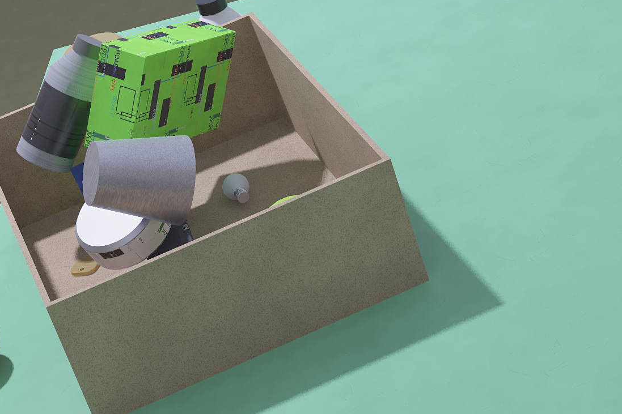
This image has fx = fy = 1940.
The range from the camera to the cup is 1.62 m.
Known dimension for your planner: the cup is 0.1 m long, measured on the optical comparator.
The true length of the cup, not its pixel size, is 0.1 m.
